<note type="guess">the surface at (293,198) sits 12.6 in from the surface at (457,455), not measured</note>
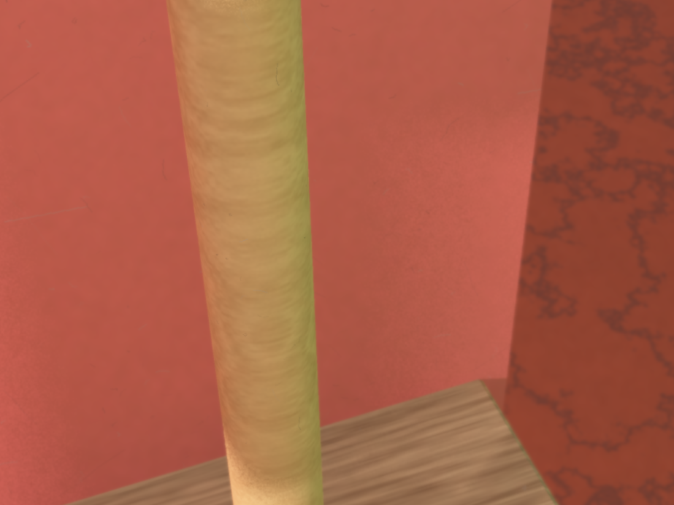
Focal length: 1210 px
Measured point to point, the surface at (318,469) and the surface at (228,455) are 0.8 in apart.
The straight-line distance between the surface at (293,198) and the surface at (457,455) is 9.8 in.
